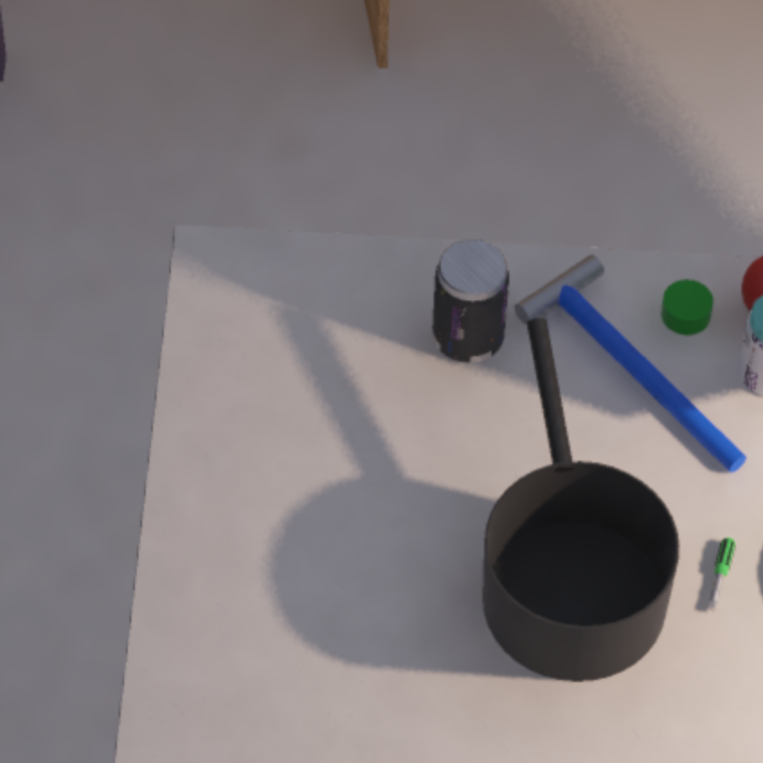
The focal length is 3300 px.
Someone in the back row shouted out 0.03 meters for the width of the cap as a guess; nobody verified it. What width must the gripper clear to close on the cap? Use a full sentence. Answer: In reality, the cap is 0.05 meters wide.
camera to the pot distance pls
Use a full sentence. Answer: The camera sees the pot at a depth of 3.49 meters.
